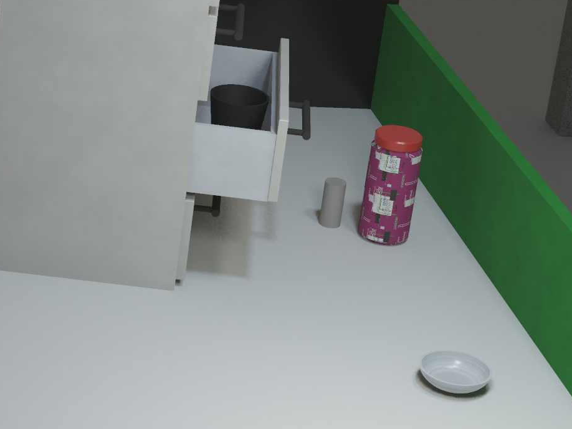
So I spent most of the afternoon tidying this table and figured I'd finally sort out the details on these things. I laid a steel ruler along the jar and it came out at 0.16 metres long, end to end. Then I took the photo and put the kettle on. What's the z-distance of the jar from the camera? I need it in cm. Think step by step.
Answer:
True size ≈ 16.0 cm (as stated)
Edge pixels: (380, 244), (400, 126)
Apparent size = √((400 - 380)² + (244 - 126)²) = 120 px
Focal length ≈ 2160 px
Distance = focal length · true size / apparent size = 2160 · 16.0 / 120 = 288.0 cm
